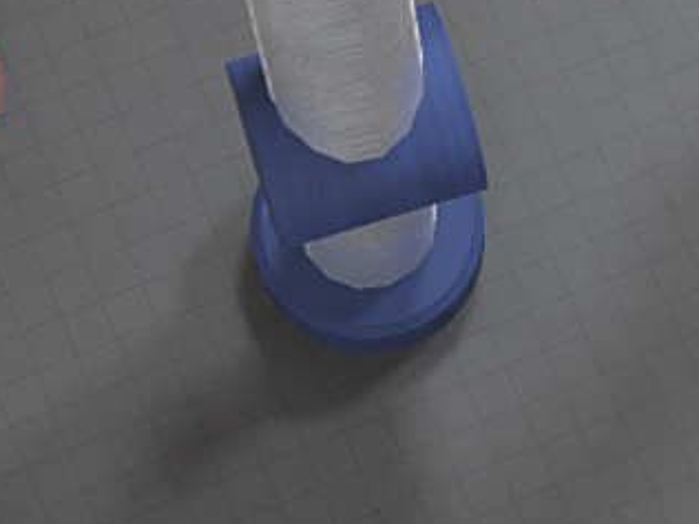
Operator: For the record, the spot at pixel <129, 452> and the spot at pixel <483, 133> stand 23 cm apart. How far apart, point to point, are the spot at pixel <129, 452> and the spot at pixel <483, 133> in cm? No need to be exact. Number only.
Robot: 23
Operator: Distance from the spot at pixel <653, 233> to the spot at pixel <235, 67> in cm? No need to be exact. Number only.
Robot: 30
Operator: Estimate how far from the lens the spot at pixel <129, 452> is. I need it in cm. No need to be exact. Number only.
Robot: 174
